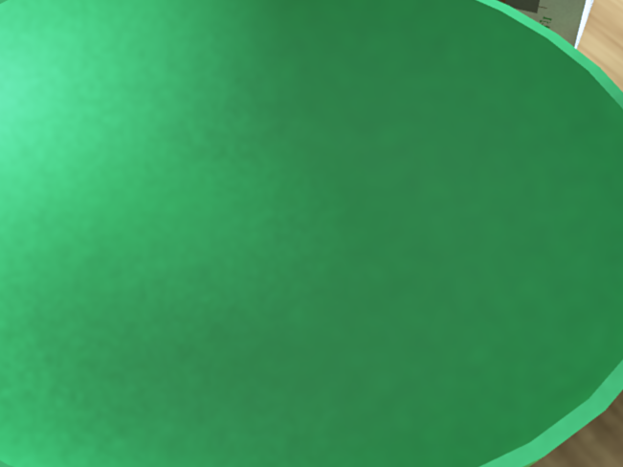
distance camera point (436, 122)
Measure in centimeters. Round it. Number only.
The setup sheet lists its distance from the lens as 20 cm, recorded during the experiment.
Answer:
20
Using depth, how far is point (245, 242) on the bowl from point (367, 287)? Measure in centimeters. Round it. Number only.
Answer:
2
